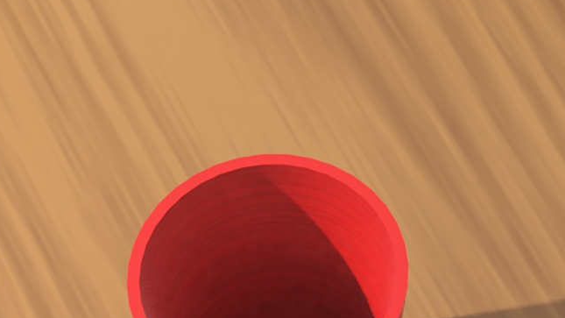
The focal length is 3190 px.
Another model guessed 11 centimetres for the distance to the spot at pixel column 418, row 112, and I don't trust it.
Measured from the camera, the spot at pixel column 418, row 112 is 89.2 centimetres away.
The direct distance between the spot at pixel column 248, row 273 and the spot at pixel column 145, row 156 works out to 7.9 centimetres.
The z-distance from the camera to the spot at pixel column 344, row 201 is 79.4 centimetres.
